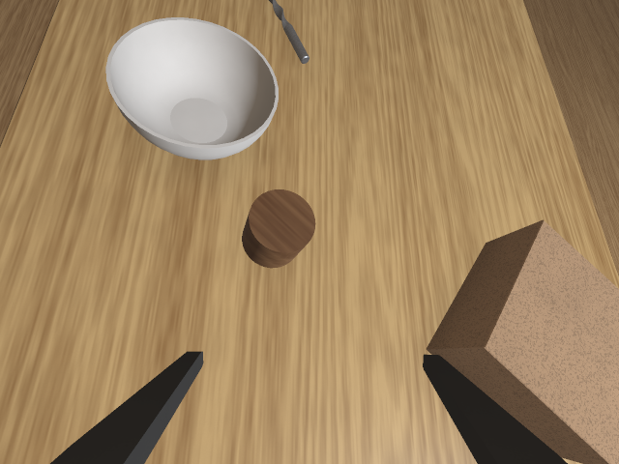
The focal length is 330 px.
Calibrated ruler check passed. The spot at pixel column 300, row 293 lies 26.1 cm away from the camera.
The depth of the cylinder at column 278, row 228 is 22.7 cm.
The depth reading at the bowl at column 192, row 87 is 29.1 cm.
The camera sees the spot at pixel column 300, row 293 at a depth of 26.1 cm.
